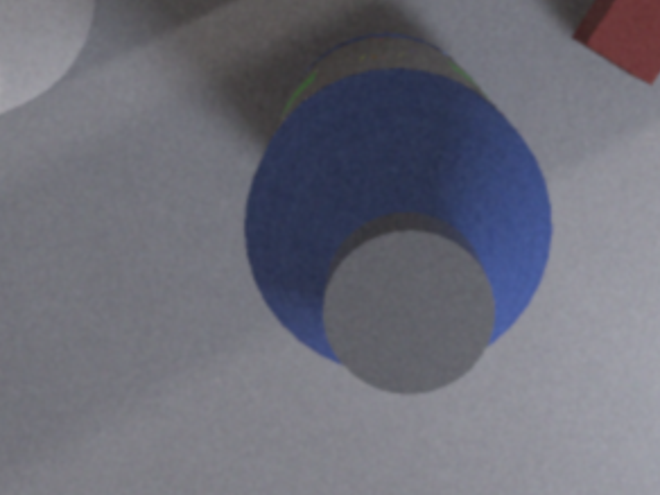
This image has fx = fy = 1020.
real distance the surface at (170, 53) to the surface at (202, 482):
15.9 centimeters
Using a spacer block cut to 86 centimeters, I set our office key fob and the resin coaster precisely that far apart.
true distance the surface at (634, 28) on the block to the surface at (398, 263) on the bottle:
17.6 centimeters
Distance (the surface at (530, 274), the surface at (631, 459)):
18.6 centimeters
